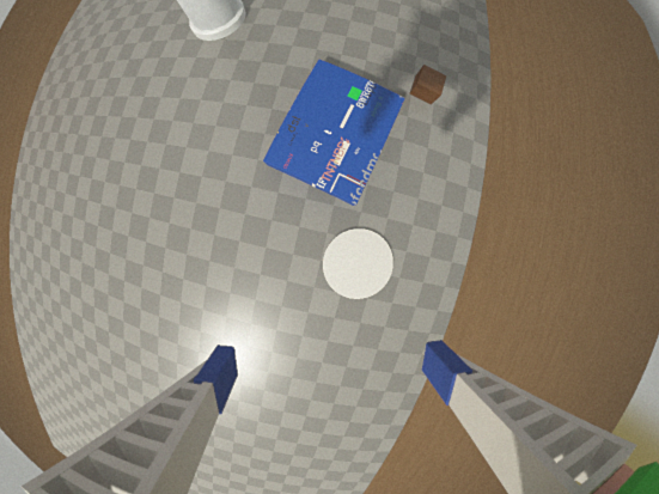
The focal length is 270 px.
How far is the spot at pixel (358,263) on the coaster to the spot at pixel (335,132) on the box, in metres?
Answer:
0.165 m
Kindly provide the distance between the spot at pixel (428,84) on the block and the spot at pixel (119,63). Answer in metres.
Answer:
0.506 m
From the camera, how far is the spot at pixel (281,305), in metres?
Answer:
0.35 m
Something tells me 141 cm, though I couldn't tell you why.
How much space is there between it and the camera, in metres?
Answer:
0.35 m
